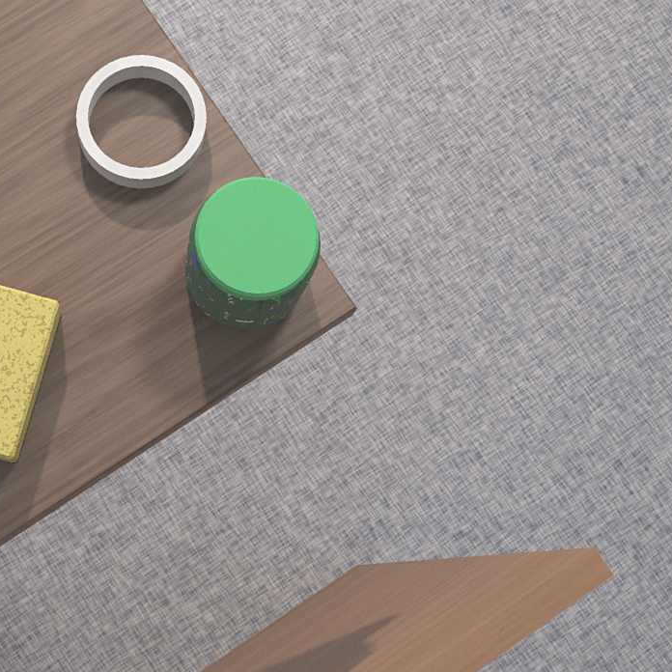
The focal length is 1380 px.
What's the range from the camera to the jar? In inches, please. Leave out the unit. 34.5
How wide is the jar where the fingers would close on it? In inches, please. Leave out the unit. 3.2
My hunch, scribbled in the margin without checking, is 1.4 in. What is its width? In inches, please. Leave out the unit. 3.2
